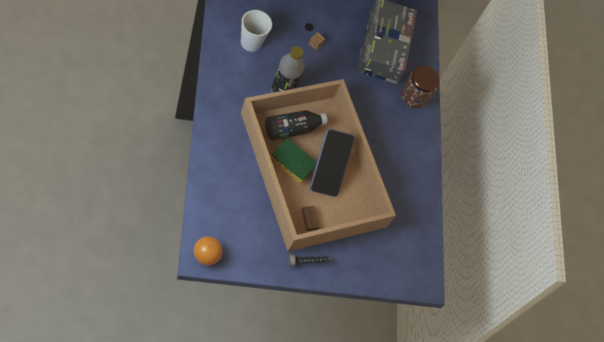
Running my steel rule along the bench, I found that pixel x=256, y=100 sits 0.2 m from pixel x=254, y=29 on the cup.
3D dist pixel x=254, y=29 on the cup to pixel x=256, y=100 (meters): 0.2
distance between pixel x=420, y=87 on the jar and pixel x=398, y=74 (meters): 0.08
